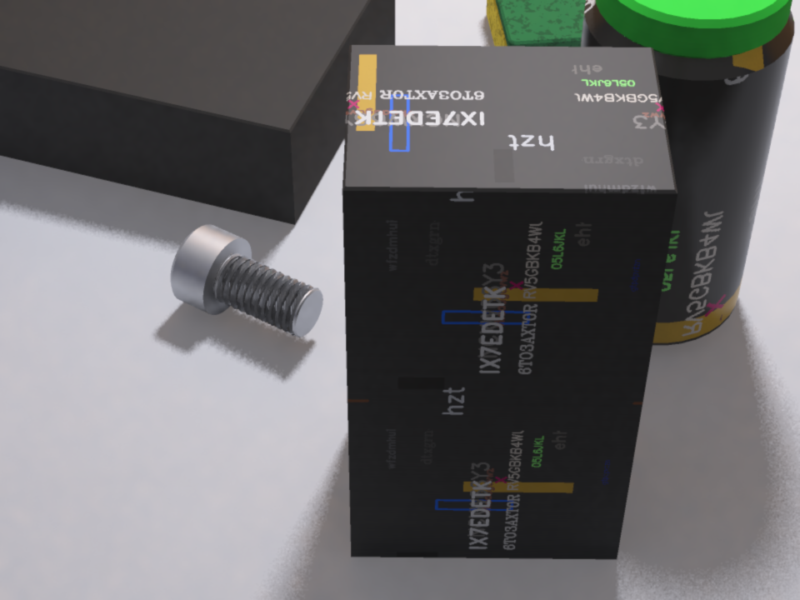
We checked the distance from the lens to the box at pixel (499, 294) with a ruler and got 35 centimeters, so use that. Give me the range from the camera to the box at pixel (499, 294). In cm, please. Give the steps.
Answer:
Depth ≈ 35.0 cm (as stated)
No estimate is needed, so the answer is 35.0 cm.
